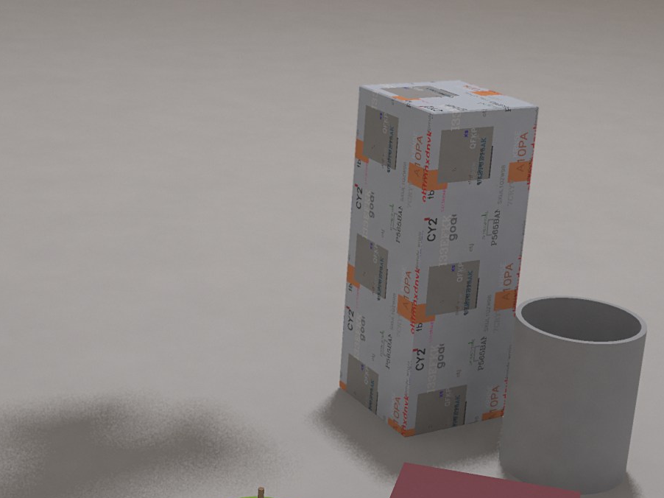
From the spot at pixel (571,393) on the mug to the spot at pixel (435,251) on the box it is 107 millimetres.
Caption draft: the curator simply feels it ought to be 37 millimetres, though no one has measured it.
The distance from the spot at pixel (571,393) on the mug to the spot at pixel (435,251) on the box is 107 millimetres.
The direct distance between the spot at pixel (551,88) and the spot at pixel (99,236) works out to 941 millimetres.
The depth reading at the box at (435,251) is 688 millimetres.
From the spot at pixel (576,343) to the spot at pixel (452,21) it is 1829 millimetres.
